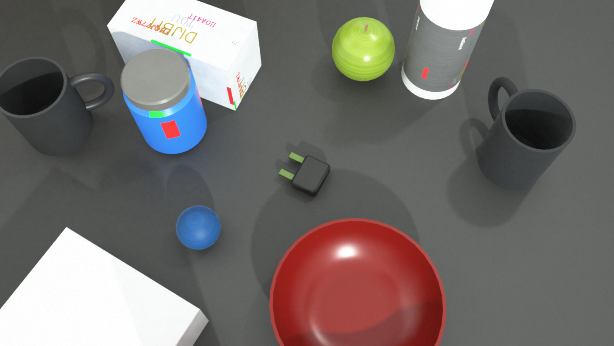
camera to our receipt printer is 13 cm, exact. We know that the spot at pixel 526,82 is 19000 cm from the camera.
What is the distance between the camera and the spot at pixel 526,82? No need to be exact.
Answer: Roughly 67 cm. The 19000 cm figure must have the wrong number or unit.
